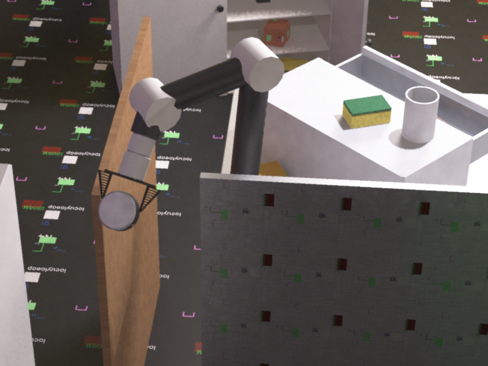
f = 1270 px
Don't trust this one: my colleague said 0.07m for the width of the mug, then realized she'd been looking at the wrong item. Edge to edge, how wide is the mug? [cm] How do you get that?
Depth ≈ 285.4 cm
Endpoints: (403, 112), (436, 116)
Size in pixels = sqrt((436 - 403)^2 + (116 - 112)^2) = 33 px
Real size = depth * size in pixels / focal length = 285.4 * 33 / 1270 = 7.4 cm
